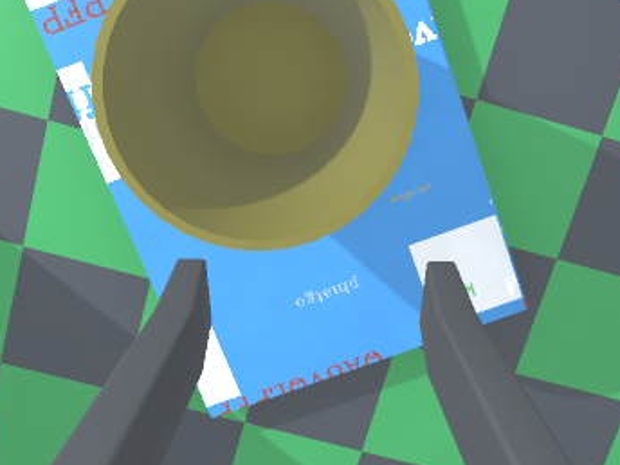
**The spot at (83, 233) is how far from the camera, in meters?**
That's 0.29 metres.

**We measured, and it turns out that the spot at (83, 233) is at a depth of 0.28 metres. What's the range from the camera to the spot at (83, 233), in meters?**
It's 0.28 metres away.

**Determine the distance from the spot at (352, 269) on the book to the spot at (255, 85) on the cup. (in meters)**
Straight line: 0.08 metres.

